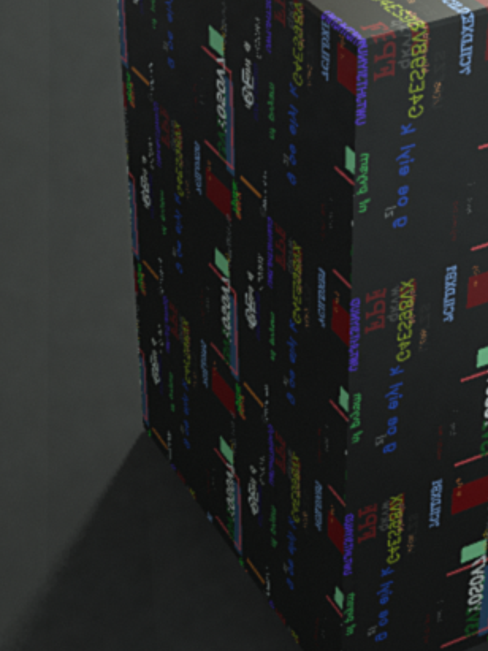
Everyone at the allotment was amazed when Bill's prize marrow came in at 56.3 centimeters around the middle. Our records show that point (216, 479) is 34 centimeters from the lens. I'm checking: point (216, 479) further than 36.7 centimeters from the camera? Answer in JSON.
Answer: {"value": false}
